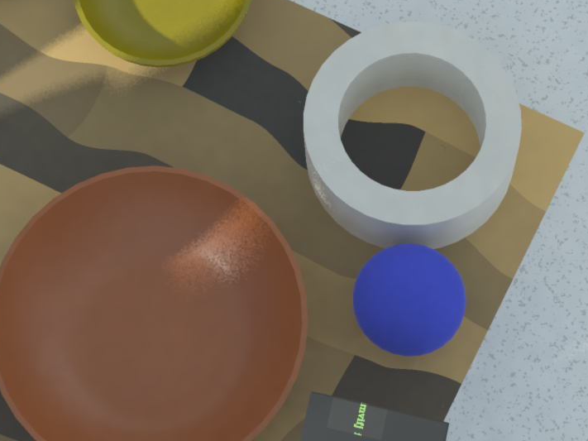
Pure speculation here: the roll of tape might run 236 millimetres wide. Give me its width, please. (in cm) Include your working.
Depth ~ 94.7 cm
Endpoints: (304, 135), (520, 135)
Size in pixels = 520 - 304 = 216 px
Focal length ~ 1840 px
True size = depth * size in pixels / focal length = 94.7 * 216 / 1840 = 11.1 cm
